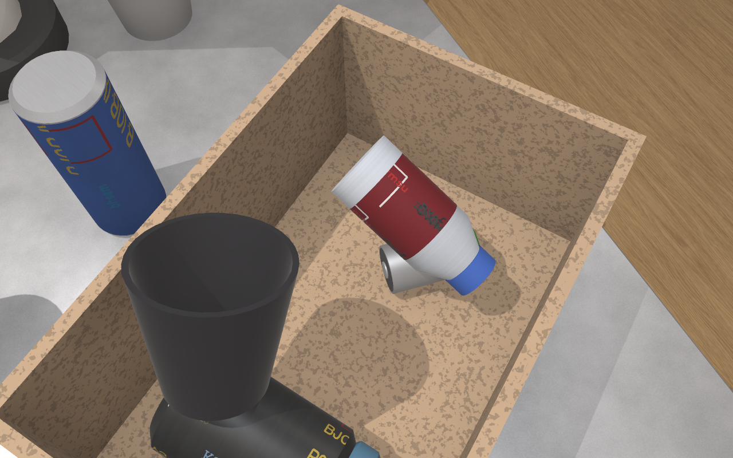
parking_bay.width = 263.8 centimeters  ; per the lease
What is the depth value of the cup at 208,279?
33.1 centimeters.
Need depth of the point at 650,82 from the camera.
147.7 centimeters.
